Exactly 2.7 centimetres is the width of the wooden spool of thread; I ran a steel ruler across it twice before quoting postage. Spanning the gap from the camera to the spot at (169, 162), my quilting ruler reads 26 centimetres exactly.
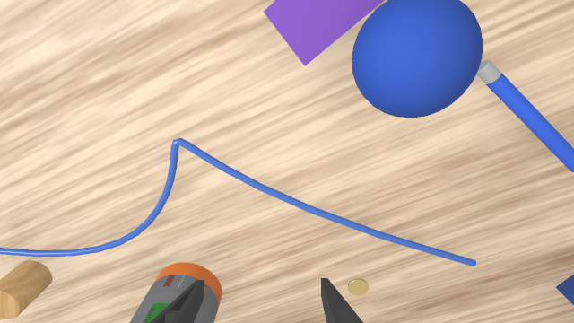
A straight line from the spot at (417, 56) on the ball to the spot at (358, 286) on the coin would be 22.7 centimetres long.
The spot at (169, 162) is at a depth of 26 centimetres.
